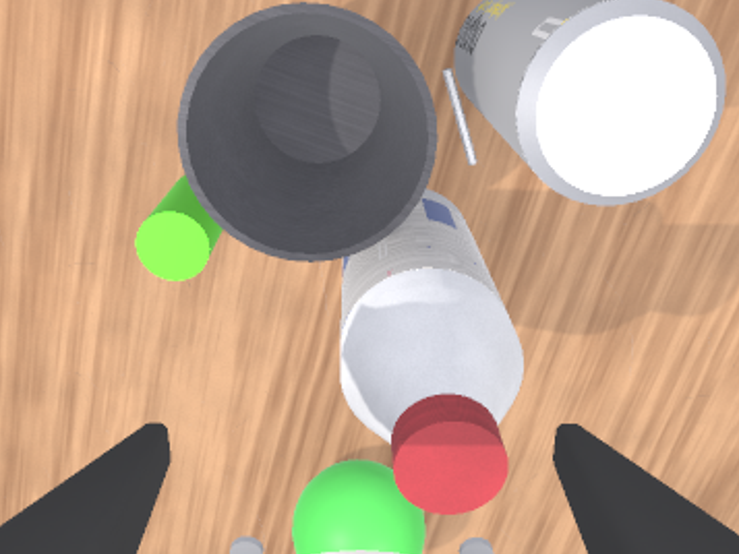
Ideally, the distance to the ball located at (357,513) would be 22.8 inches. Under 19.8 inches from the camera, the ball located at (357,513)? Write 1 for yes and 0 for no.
1
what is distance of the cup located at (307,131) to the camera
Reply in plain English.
12.5 inches, roughly.
